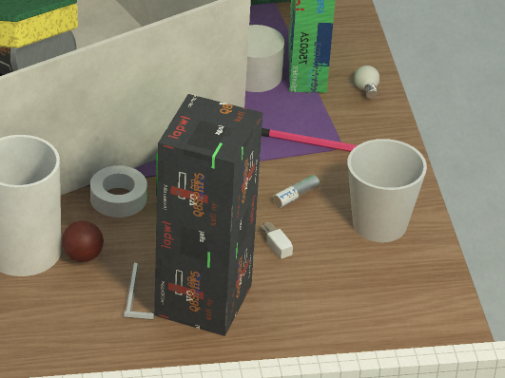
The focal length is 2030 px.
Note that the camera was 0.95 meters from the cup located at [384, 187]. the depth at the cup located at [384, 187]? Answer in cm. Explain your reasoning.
Distance ≈ 95.0 cm (your figure)
Answer: 95.0 cm
